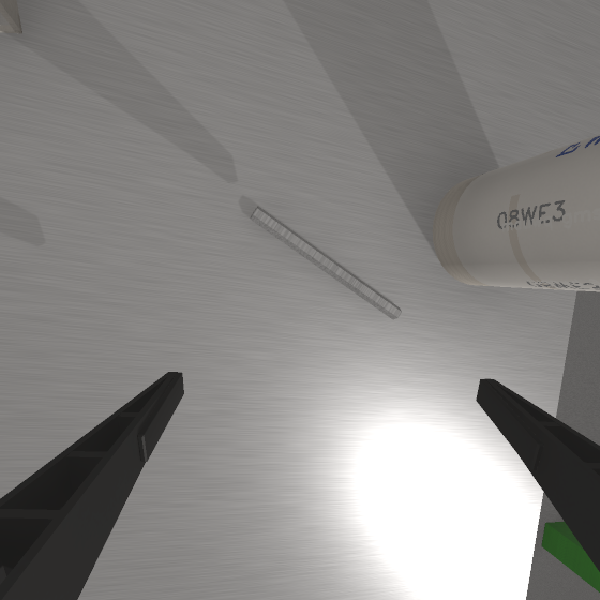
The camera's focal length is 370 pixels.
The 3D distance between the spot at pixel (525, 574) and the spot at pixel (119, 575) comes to 221 mm.
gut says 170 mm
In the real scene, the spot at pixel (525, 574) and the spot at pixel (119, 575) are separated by 221 mm, point to point.
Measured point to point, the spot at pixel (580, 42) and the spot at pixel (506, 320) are 155 mm apart.
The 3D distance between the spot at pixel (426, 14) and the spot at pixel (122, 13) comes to 133 mm.
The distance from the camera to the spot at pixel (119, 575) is 154 mm.
